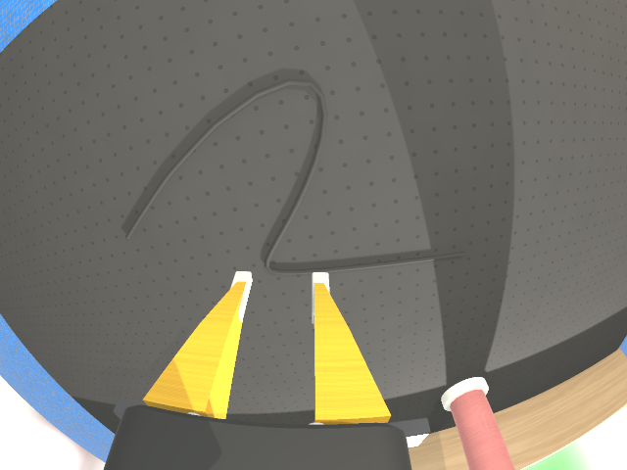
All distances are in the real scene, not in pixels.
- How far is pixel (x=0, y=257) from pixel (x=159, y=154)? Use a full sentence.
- Measured in 3D, the distance from pixel (x=0, y=257) to pixel (x=159, y=154) is 0.39 meters.
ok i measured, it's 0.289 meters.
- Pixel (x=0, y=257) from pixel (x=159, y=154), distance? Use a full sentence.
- Taking depth into account, pixel (x=0, y=257) and pixel (x=159, y=154) are 0.289 meters apart.
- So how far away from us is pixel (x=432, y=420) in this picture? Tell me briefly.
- In camera coordinates, pixel (x=432, y=420) has a depth of 0.363 meters.
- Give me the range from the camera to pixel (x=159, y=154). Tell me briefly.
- The camera is separated from pixel (x=159, y=154) by 0.172 meters.
